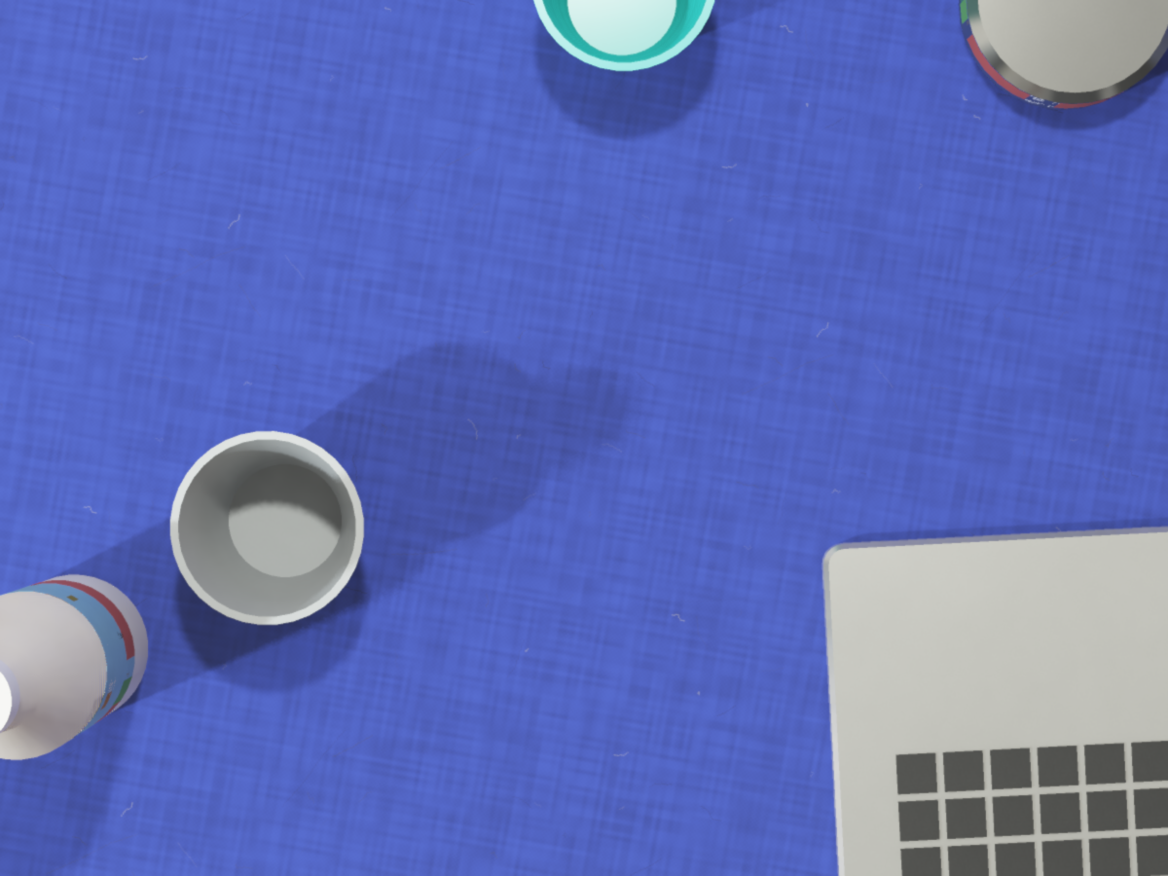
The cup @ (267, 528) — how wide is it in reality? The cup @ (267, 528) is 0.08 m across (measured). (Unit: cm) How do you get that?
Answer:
Physical size: about 8.0 cm (from the question)
There's nothing to calculate: the width is 8.0 cm.
